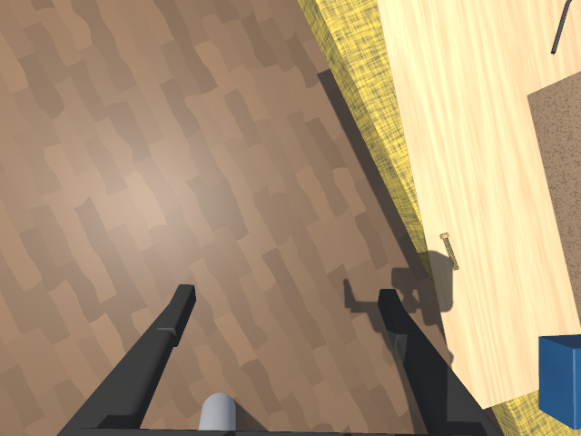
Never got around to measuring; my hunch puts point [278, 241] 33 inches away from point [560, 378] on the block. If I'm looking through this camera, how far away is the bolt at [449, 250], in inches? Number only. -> 9.6
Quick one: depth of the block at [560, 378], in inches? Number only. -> 9.5
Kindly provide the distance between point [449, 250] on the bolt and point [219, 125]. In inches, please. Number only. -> 31.4
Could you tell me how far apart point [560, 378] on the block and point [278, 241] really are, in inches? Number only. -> 29.1
